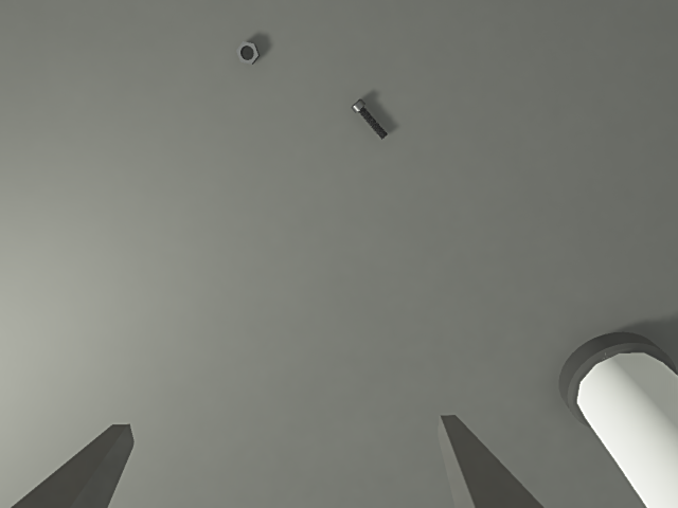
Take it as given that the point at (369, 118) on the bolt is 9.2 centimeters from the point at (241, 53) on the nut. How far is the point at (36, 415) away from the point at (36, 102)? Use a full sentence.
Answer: The vector from the point at (36, 415) to the point at (36, 102) has a length of 26.8 centimeters.
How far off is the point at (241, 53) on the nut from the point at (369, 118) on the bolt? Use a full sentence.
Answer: A straight line from the point at (369, 118) on the bolt to the point at (241, 53) on the nut would be 9.2 centimeters long.
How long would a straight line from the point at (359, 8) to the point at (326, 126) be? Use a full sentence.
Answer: The point at (359, 8) and the point at (326, 126) are 7.5 centimeters apart.
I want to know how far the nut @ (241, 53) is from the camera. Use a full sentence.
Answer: In camera coordinates, the nut @ (241, 53) has a depth of 29.8 centimeters.
